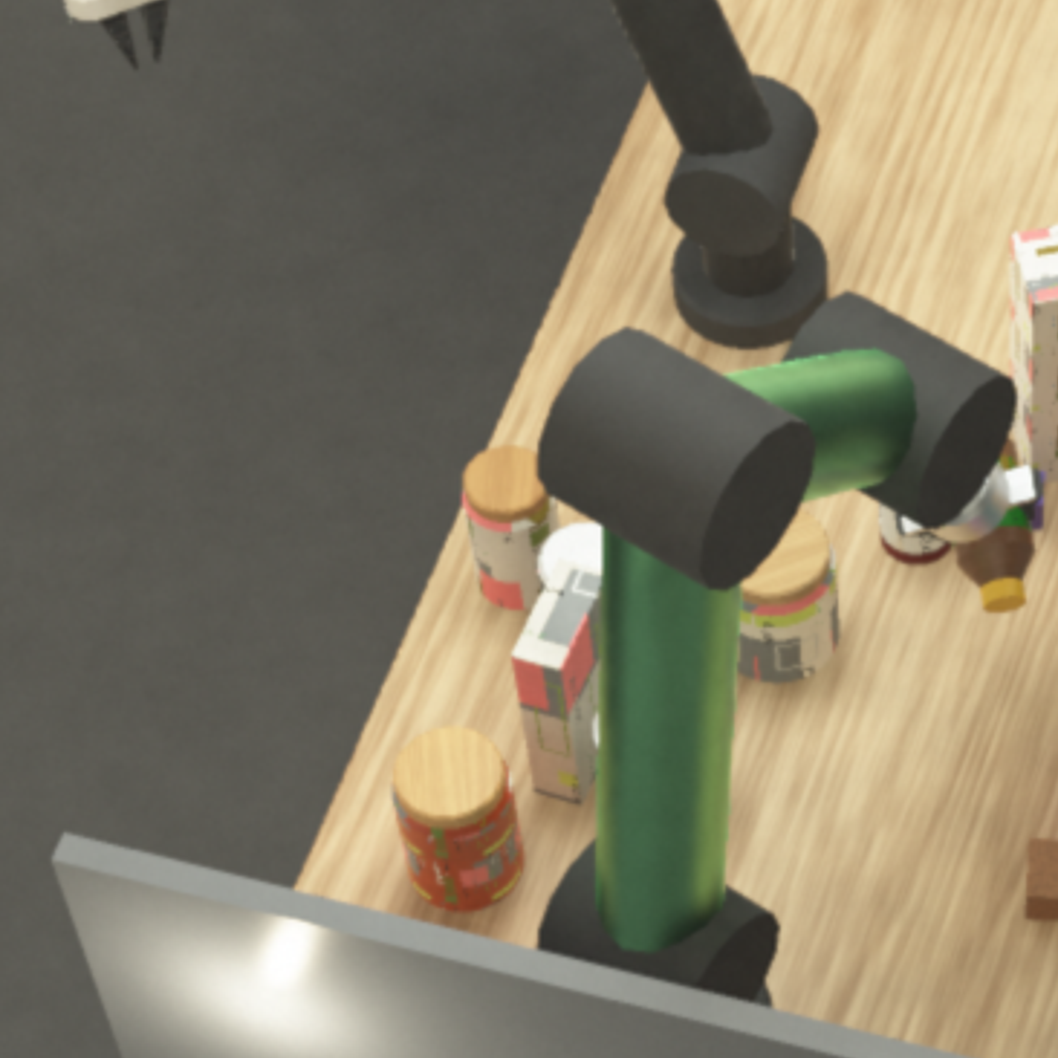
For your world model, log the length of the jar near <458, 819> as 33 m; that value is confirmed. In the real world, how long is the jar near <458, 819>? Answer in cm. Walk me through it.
33 m can't be right, so I'll go by the picture.
Depth: about 284.2 cm
Edge pixels: (439, 729), (475, 910)
Apparent size = sqrt((475 - 439)^2 + (910 - 729)^2) = 185 px
Focal length: about 4130 px
Real size = depth * apparent size / focal length = 284.2 * 185 / 4130 = 12.7 cm
